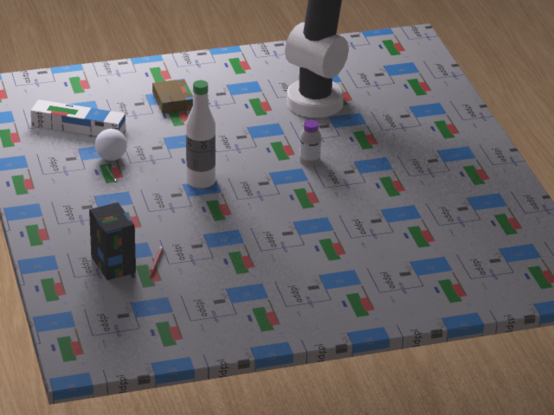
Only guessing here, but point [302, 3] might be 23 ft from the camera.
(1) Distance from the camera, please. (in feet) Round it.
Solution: It's 20 ft away.
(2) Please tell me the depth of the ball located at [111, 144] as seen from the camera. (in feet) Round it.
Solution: Close to 13 ft.
